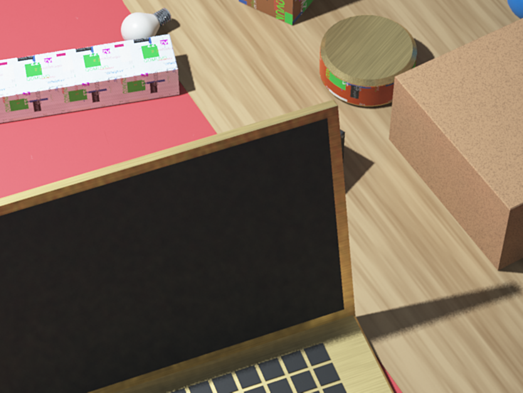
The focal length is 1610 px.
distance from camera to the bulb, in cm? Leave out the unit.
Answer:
144
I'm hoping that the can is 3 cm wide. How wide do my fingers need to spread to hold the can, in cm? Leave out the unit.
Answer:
8
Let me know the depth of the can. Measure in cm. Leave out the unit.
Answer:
140
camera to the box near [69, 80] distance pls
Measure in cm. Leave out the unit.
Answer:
140
